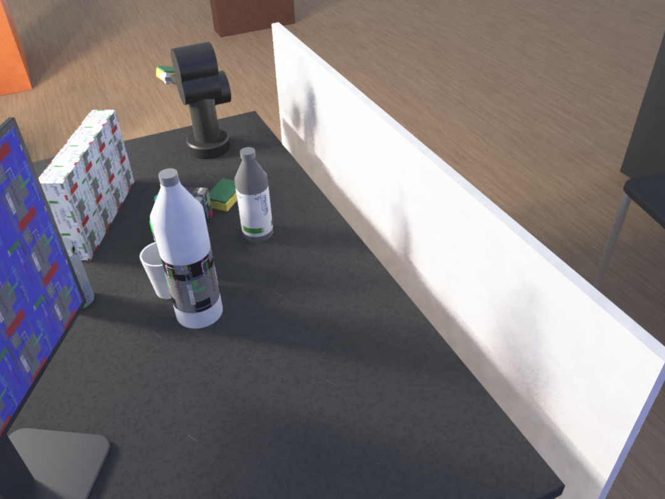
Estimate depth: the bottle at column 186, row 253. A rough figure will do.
103 cm
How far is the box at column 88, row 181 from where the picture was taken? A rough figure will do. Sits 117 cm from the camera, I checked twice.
117 cm
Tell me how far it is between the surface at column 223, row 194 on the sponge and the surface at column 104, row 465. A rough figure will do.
62 cm
